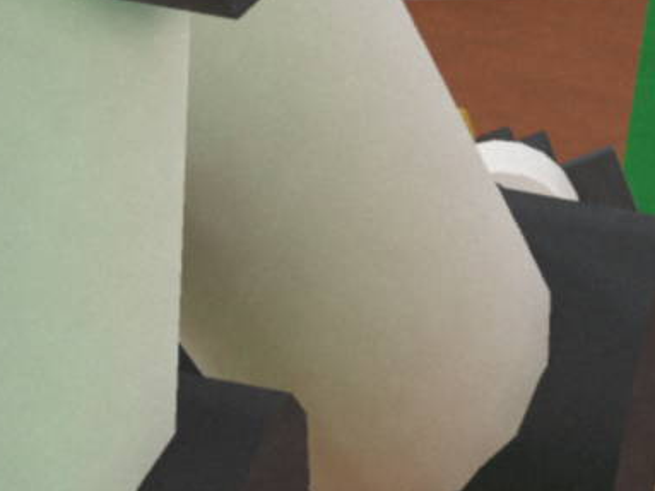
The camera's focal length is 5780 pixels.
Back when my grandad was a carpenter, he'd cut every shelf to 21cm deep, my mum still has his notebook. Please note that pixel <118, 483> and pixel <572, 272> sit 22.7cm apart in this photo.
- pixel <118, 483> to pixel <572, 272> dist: 22.7cm
